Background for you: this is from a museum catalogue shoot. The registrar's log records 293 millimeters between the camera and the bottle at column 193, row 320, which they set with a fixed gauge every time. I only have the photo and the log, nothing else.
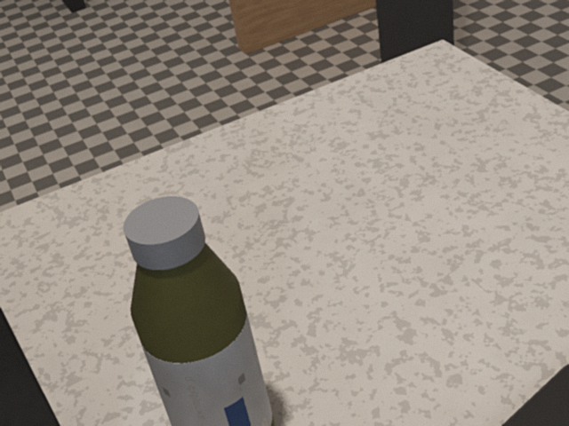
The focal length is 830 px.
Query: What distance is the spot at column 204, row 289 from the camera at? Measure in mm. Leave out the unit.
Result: 293
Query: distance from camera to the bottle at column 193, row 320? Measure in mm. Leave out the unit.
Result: 293
